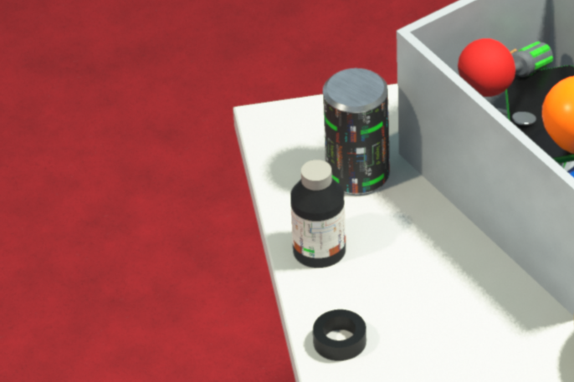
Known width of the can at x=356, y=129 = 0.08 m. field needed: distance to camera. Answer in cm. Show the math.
Actual span = 8.0 cm (as stated)
Edge pixels: (325, 132), (388, 130)
Span in pixels = sqrt((388 - 325)^2 + (132 - 130)^2) = 63 px
Focal length: about 3350 px
Distance from the camera = focal length * actual span / span in pixels = 3350 * 8.0 / 63 = 425.4 cm
